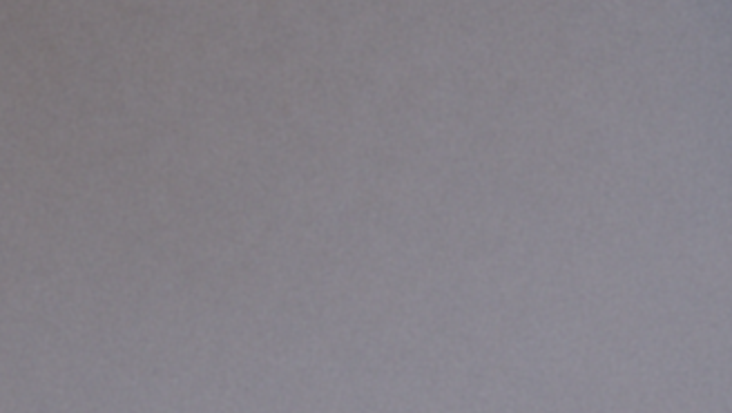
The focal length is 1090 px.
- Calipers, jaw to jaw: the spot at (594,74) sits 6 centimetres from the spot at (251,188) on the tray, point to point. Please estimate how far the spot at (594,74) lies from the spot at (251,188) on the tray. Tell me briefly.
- 6 centimetres
